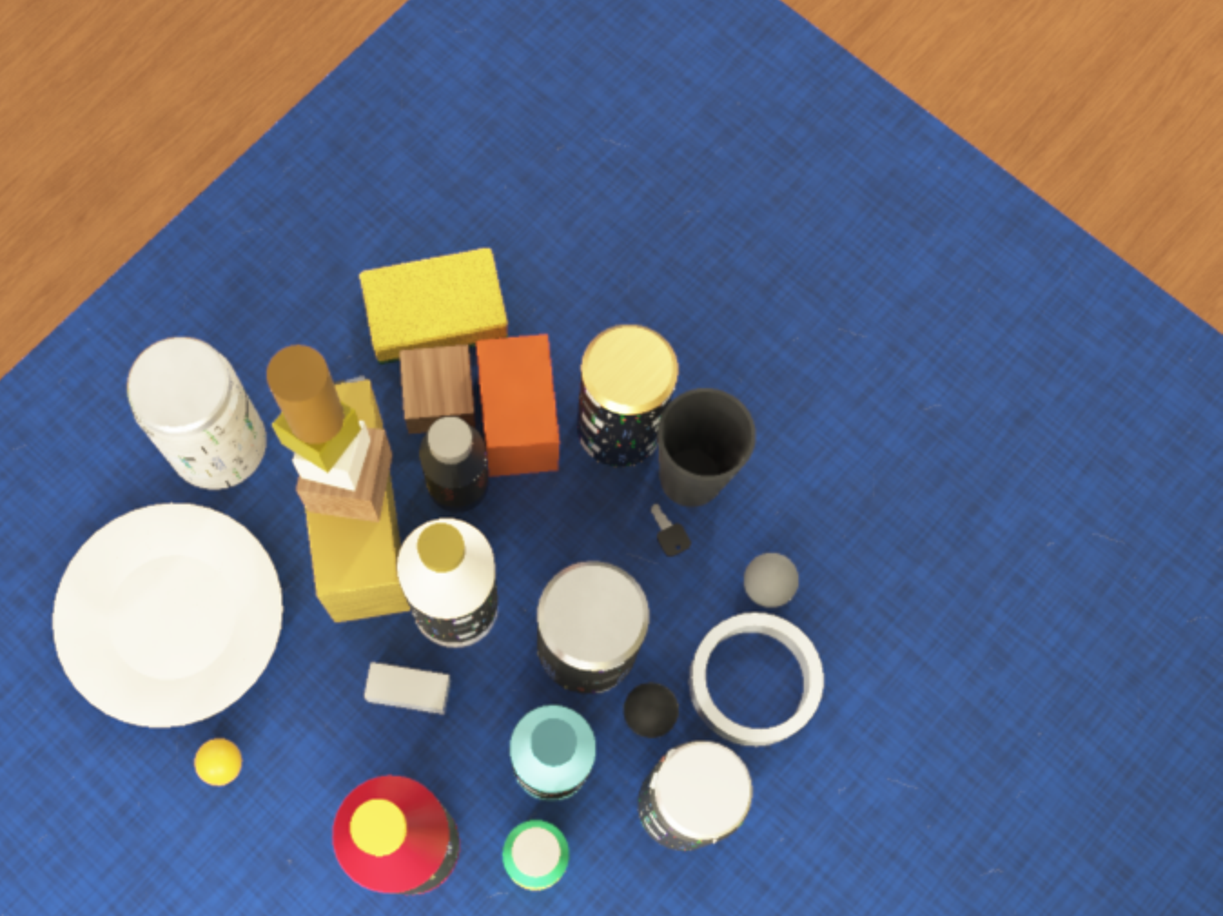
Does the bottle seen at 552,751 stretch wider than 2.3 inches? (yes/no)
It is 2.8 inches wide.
Yes.
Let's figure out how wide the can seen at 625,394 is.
The can seen at 625,394 measures 3.2 inches across.
